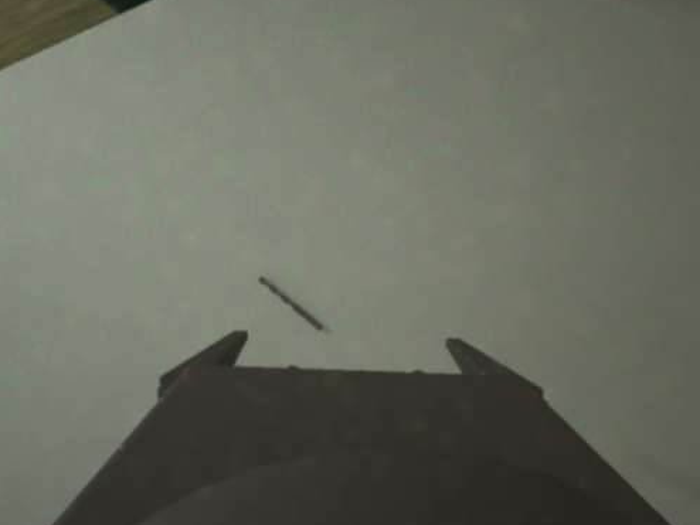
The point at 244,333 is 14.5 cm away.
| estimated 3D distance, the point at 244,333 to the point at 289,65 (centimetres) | 18.6 |
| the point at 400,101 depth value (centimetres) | 23.9 |
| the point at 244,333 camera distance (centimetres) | 14.5 |
